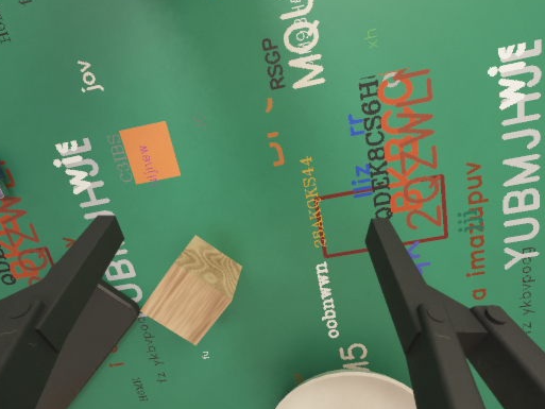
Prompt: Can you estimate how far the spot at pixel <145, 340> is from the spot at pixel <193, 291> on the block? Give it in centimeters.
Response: 10 cm

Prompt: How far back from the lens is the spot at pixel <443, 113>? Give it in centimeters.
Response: 17.5 cm

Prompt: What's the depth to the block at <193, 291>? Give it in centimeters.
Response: 17.3 cm

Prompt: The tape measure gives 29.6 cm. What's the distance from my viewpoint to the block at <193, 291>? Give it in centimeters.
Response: 29.6 cm

